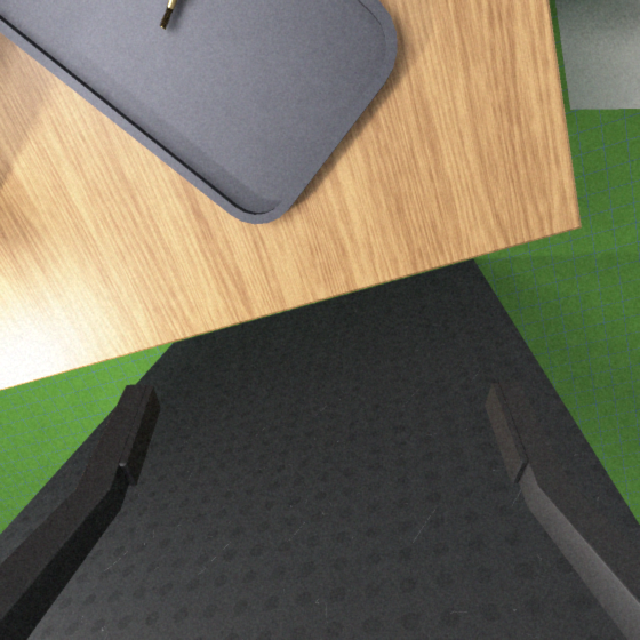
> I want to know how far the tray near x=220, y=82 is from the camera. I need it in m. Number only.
0.337
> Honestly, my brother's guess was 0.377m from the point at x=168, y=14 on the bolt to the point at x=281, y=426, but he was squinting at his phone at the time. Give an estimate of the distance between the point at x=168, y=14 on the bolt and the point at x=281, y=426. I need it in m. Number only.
0.615
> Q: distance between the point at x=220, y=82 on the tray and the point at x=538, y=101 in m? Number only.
0.218
